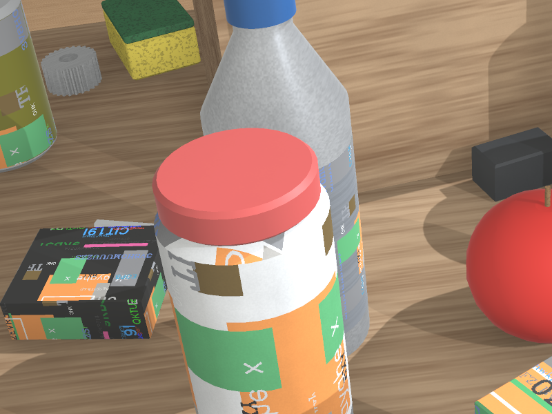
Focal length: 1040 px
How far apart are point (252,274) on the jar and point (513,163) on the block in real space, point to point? 27.1 cm
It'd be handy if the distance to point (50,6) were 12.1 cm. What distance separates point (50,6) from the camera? 353.6 cm
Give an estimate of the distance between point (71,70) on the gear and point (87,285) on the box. 28.6 cm
